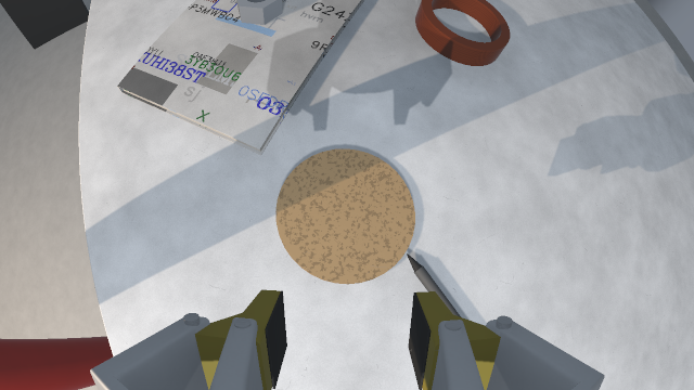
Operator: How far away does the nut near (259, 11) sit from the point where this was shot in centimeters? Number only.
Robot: 25.5
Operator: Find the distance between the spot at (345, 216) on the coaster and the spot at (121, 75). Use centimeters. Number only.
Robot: 24.2
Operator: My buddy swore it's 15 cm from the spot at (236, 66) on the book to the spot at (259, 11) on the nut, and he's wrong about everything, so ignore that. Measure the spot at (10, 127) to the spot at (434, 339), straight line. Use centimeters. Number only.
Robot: 197.9
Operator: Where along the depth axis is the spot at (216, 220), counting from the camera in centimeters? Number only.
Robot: 22
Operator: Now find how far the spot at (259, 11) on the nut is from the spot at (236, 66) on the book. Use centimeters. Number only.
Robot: 5.5
